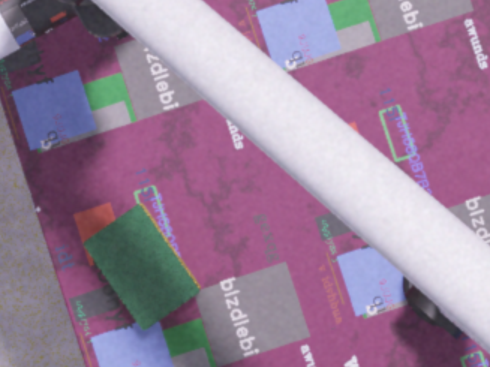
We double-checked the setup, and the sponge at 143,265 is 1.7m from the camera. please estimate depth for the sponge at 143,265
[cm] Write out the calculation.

Depth = 170.0 cm (given)
There's nothing to calculate: the depth is 170.0 cm.
